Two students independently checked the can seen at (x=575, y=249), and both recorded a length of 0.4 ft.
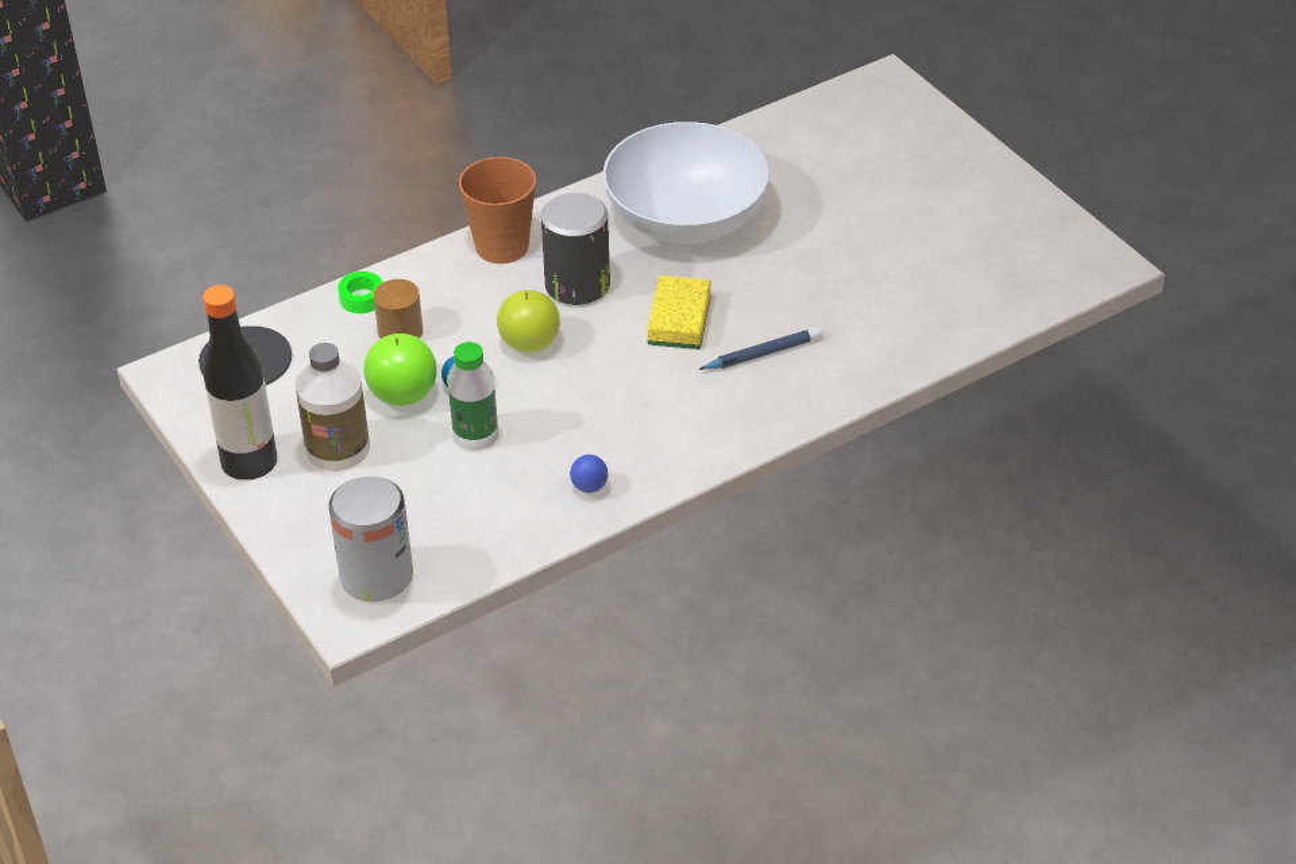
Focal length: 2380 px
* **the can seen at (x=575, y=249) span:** 0.4 ft
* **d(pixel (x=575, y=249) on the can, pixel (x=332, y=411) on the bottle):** 1.1 ft
